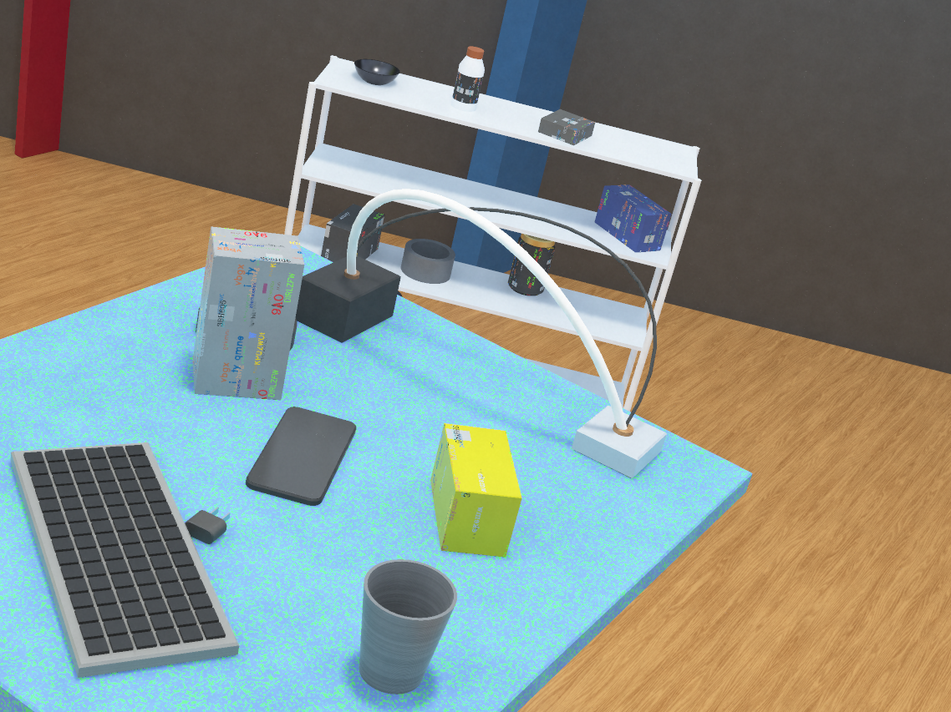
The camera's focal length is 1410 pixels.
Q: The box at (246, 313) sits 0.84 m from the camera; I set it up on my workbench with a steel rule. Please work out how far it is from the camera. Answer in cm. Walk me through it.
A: Depth = 84.0 cm (from the question)
There's nothing to calculate: the depth is 84.0 cm.
